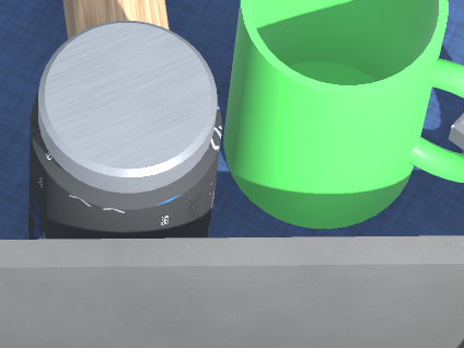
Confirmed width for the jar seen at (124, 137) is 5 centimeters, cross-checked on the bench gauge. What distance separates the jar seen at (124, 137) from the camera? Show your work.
Actual size ≈ 5.0 cm (as stated)
Edge pixels: (30, 130), (221, 130)
Apparent size = 221 - 30 = 191 px
Focal length ≈ 3430 px
Depth = focal length · actual size / apparent size = 3430 · 5.0 / 191 = 89.8 cm
